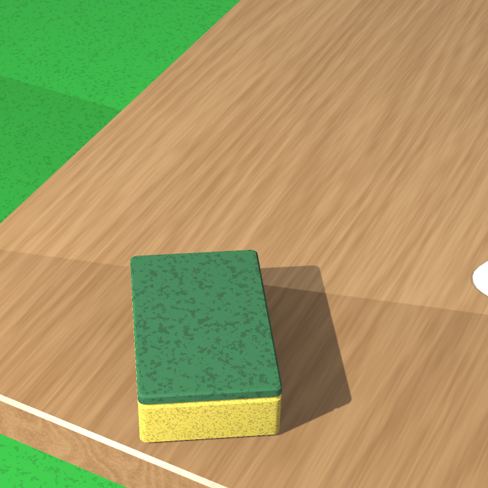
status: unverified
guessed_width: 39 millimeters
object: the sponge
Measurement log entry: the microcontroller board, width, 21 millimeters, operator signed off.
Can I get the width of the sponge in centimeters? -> I'd estimate 6.5 cm.
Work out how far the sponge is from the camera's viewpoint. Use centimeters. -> Its depth is about 54.8 cm.
